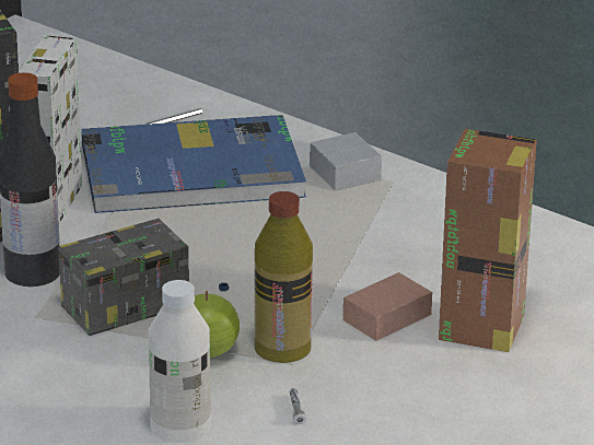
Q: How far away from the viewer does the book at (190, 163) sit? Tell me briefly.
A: Looks like 2.63 m.
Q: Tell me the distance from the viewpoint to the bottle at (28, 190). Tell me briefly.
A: It's 2.38 m away.
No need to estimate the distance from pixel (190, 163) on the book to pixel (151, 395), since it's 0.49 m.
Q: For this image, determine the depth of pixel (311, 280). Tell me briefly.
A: The camera is 2.28 m from pixel (311, 280).
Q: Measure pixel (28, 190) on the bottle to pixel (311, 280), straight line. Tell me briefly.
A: I get 0.31 m.
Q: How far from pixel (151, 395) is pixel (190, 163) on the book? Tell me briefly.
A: That's given as 0.49 m.
